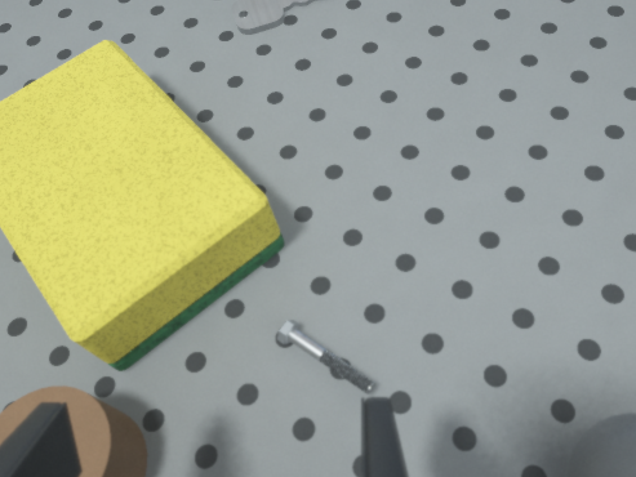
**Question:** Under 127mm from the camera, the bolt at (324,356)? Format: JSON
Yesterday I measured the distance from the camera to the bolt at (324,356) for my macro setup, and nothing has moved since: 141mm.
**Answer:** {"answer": false}

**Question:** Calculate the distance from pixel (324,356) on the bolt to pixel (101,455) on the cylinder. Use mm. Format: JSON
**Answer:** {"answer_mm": 52}

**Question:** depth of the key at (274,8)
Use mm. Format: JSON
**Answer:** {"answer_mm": 210}

